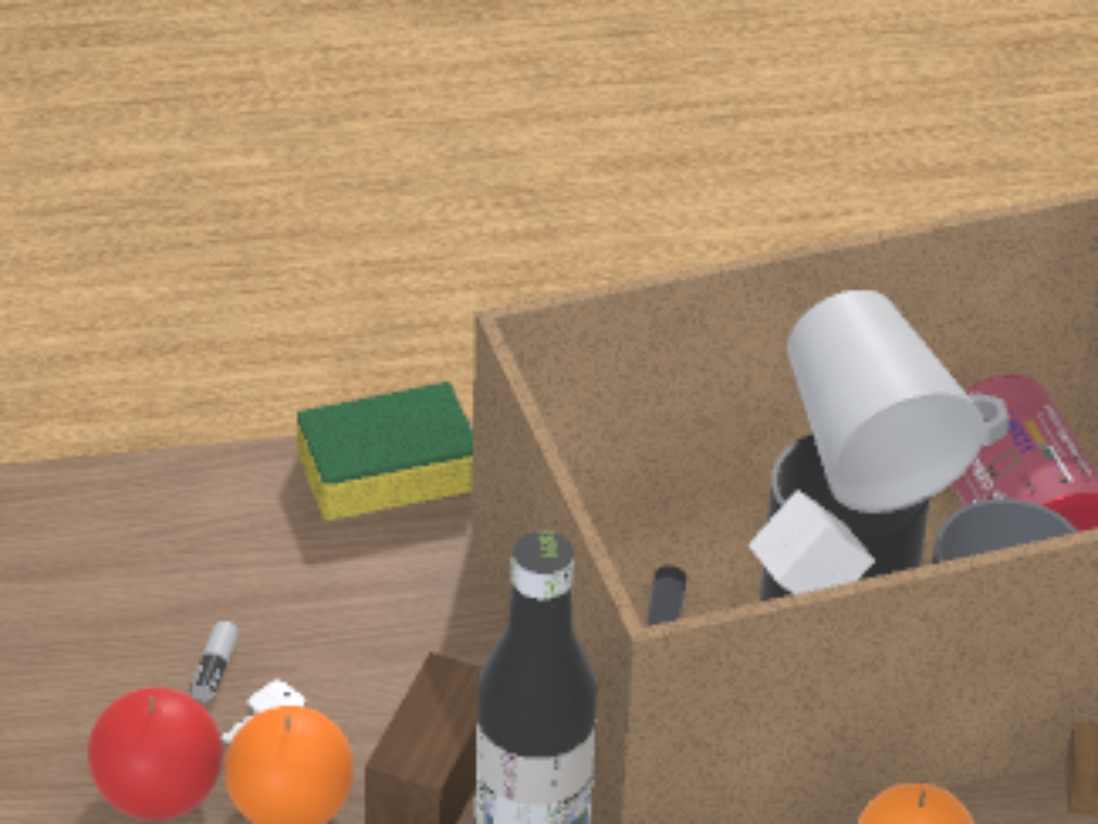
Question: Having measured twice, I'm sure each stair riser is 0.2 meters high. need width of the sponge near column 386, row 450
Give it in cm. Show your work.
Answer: Distance ≈ 225.4 cm
Edge pixels: (375, 395), (397, 504)
Size in pixels = √((397 − 375)² + (504 − 395)²) = 111 px
Focal length ≈ 3910 px
Physical size = distance × size in pixels ÷ focal length = 225.4 × 111 ÷ 3910 = 6.4 cm
